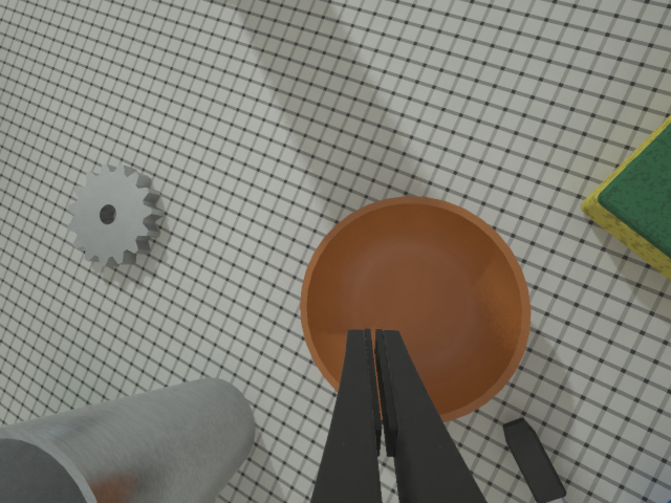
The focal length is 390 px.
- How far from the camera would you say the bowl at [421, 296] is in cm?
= 17.6
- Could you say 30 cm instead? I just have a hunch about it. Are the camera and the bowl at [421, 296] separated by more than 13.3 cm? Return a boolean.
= True
